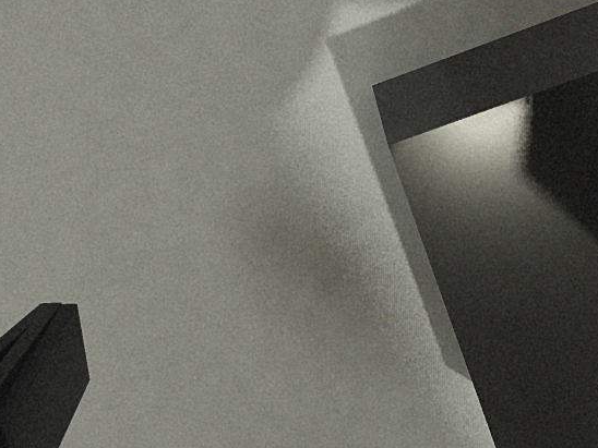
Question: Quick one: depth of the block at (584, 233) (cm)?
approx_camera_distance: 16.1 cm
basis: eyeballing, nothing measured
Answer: 12.9

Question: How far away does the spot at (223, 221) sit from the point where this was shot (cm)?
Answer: 17.8

